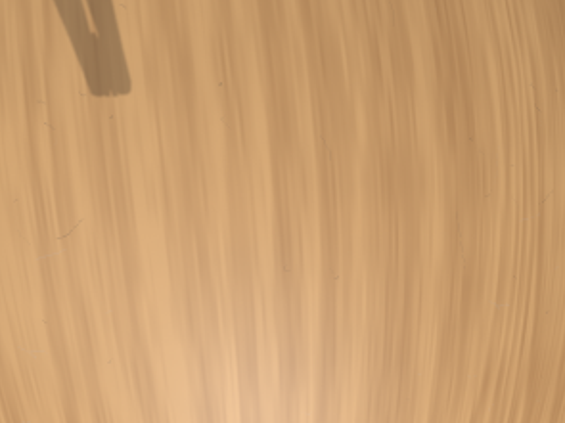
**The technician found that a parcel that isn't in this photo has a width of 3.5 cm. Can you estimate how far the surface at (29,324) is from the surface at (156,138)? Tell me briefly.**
About 11 cm, straight-line.

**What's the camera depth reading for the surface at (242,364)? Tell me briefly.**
22 cm from the camera.

